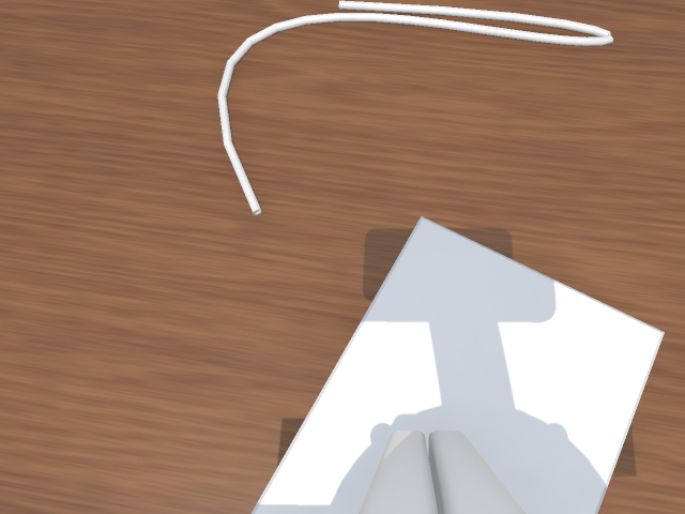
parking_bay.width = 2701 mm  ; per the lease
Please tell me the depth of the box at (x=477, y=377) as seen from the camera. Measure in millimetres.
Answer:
115
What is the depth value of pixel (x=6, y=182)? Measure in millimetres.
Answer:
214
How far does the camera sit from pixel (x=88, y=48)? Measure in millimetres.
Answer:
237
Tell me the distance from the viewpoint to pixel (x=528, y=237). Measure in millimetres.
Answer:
192
